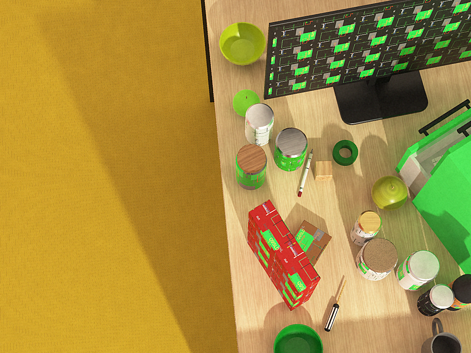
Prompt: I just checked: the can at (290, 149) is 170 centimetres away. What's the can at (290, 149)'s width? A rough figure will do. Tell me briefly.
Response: 7 centimetres

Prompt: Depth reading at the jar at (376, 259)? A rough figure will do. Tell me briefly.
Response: The depth is 164 centimetres.

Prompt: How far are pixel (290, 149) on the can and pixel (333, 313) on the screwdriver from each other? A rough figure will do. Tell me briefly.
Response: I get 37 centimetres.

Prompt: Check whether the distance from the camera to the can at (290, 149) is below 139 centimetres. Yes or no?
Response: No.

